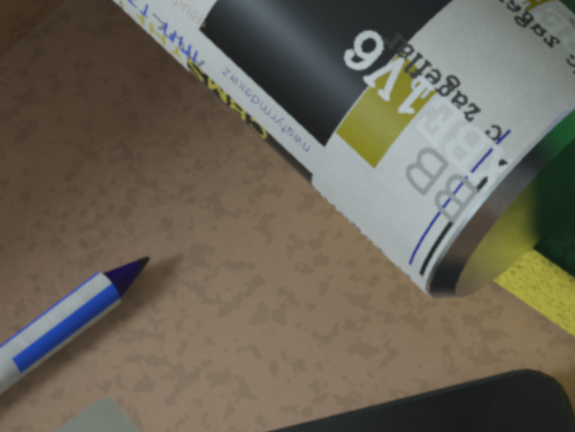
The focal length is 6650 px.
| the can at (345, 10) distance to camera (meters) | 1.42 |
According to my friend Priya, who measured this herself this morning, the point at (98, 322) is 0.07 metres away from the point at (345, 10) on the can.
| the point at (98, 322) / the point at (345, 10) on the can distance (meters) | 0.07 |
